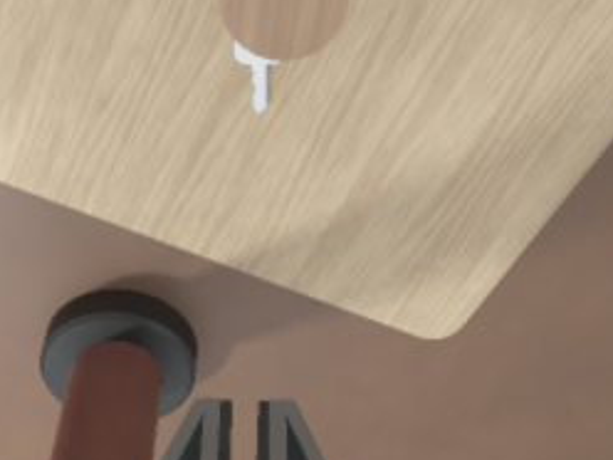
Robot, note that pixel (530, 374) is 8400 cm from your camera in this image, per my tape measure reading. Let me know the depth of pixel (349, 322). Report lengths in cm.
Looks like 56.5 cm.
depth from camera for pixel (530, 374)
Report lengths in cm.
I think there's been a mix-up: it looks like 59.4 cm, not 8400 cm.
